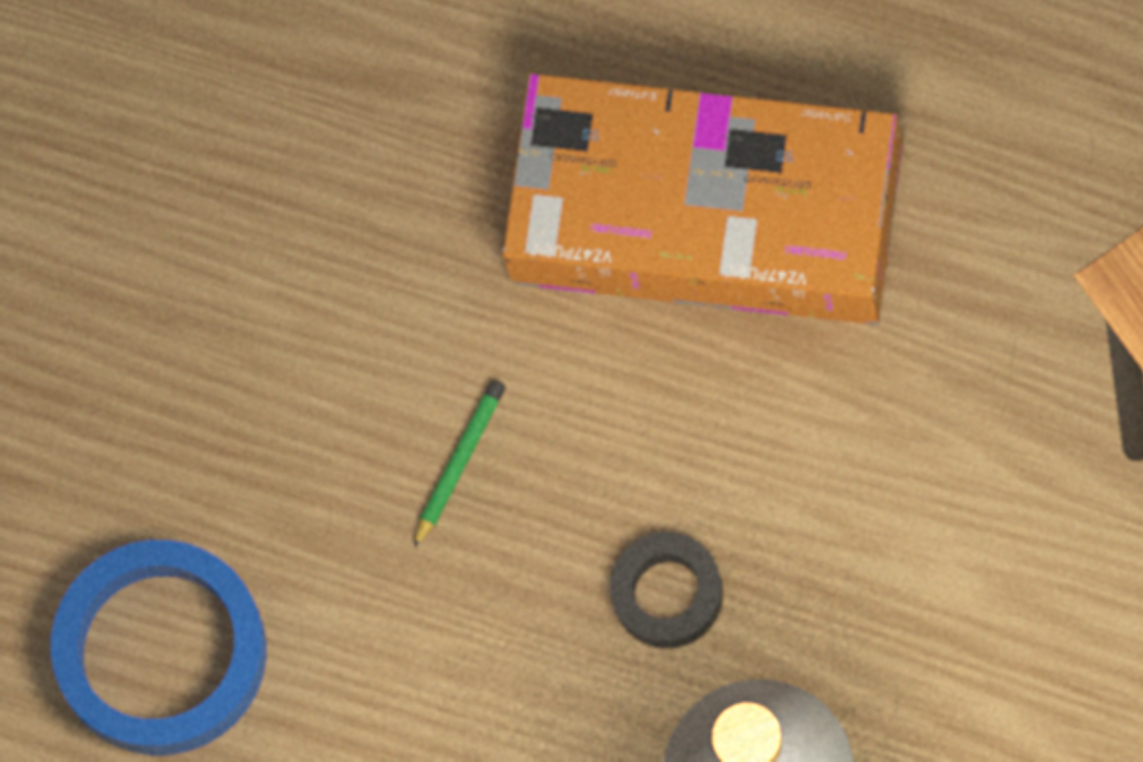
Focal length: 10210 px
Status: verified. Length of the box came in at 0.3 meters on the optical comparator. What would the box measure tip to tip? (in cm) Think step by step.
True size = 30.0 cm (given)
Answer: 30.0 cm
